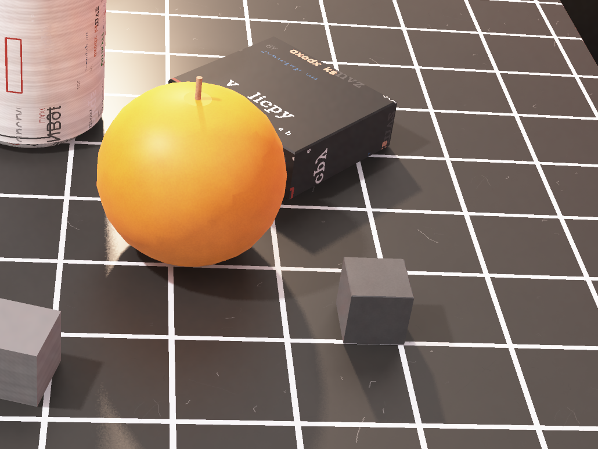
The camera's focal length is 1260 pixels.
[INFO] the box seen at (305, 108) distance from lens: 62.4 centimeters
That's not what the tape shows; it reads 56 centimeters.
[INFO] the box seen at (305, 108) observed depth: 56 centimeters
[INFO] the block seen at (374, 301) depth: 46.2 centimeters
